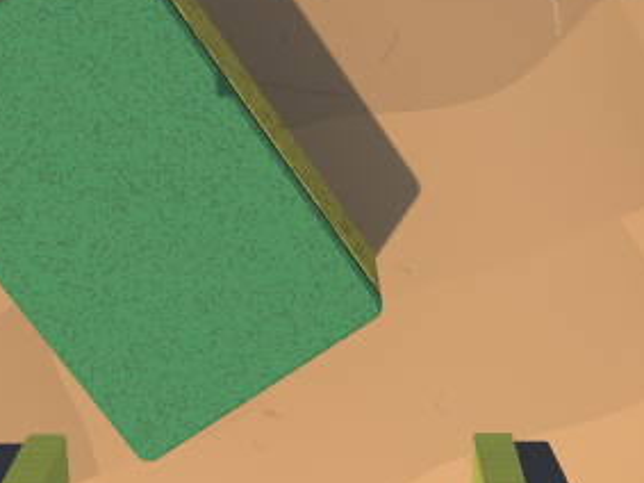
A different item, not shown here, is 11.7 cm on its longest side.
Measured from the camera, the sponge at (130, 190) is 24.5 cm away.
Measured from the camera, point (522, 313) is 29 cm away.
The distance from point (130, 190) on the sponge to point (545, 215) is 9.8 cm.
